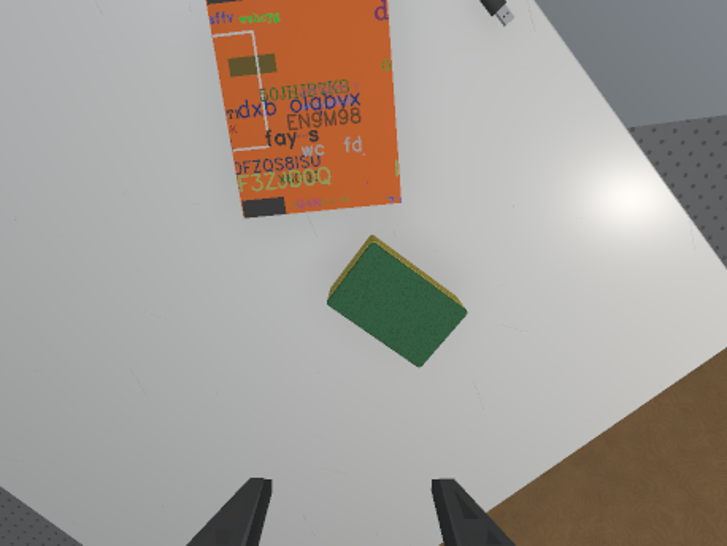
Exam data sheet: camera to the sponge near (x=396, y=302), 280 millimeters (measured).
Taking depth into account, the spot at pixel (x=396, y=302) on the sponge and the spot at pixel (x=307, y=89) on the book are 149 millimeters apart.
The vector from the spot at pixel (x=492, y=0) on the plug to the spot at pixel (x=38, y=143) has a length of 315 millimeters.
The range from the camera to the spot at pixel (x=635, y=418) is 404 millimeters.
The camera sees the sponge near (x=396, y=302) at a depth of 280 millimeters.
